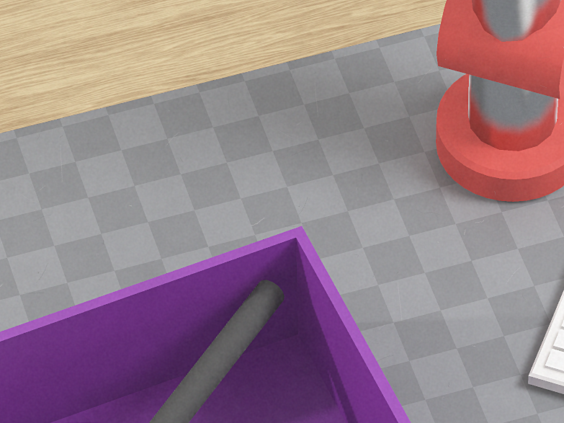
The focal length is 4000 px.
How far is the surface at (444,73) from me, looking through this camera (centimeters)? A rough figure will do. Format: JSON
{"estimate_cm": 312}
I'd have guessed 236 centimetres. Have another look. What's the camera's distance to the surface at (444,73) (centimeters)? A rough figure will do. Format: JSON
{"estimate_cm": 312}
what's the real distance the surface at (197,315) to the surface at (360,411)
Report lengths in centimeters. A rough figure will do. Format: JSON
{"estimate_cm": 14}
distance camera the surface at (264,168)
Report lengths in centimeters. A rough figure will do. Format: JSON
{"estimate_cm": 306}
